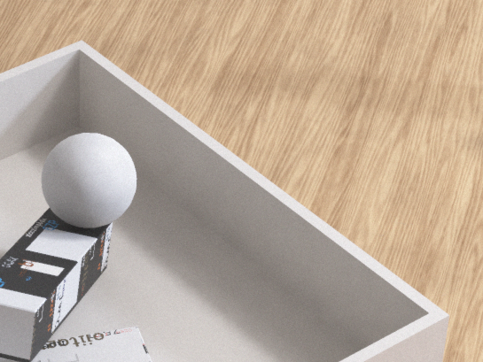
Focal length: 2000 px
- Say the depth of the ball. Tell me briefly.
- It's roughly 1.37 metres from the lens.
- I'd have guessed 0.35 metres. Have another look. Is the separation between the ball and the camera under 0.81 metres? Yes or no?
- No
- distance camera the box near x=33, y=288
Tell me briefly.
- Somewhere near 1.3 metres.
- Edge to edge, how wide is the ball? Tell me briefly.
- Something like 0.06 metres.
